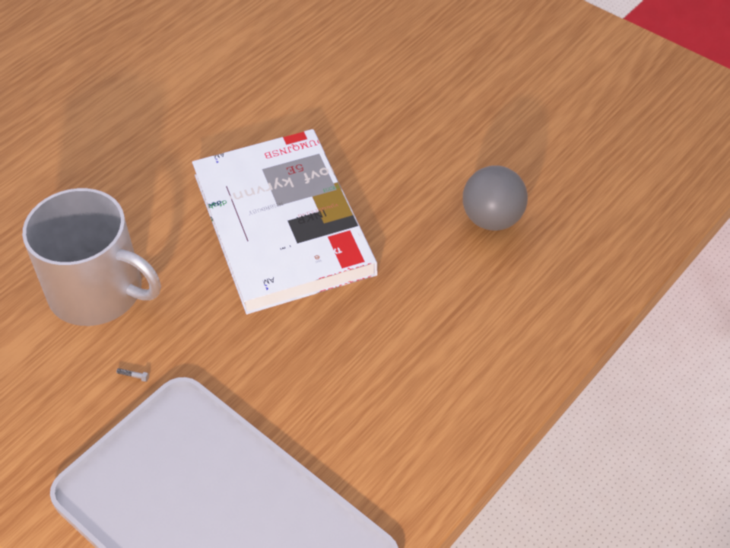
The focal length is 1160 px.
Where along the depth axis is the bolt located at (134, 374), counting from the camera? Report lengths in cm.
In camera coordinates, the bolt located at (134, 374) has a depth of 101.6 centimeters.
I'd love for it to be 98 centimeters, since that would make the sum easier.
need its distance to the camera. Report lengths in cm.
The bolt located at (134, 374) sits 101.6 centimeters from the camera.
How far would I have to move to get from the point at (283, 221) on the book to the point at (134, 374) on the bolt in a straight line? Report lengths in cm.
Going straight from the point at (283, 221) on the book to the point at (134, 374) on the bolt covers 20.6 centimeters.
